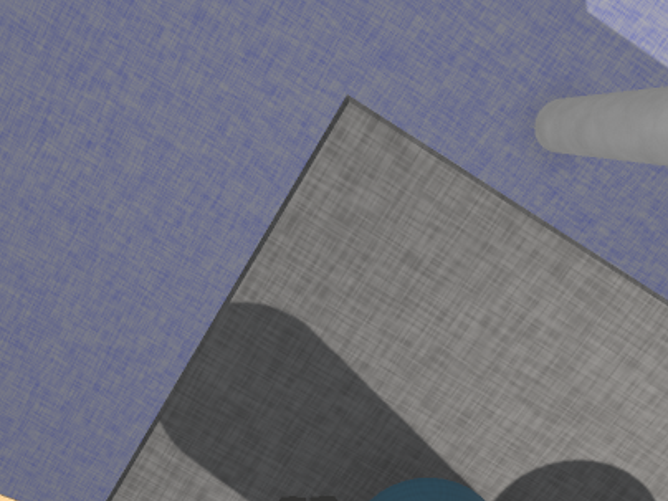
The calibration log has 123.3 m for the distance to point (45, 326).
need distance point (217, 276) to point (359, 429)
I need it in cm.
About 96.9 centimeters.
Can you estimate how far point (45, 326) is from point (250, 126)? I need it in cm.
About 53.8 centimeters.
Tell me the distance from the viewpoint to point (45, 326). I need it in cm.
Roughly 123.3 centimeters. The 123.3 m figure must have the wrong number or unit.
